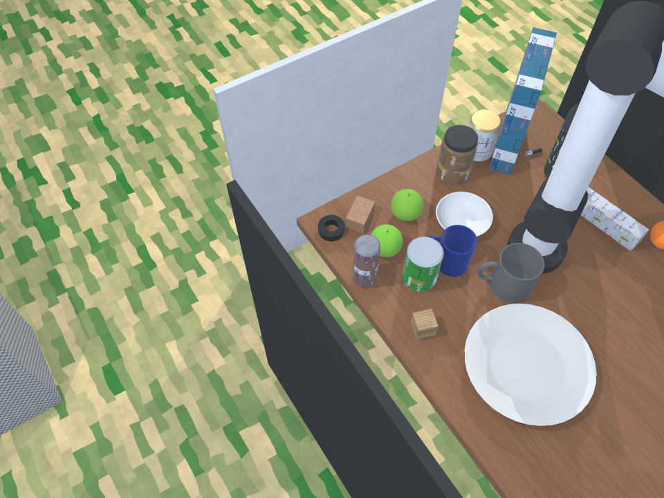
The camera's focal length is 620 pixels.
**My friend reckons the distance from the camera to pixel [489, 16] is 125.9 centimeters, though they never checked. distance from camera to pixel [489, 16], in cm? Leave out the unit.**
294.2

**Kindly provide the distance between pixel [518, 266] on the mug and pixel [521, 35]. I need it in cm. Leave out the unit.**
190.4

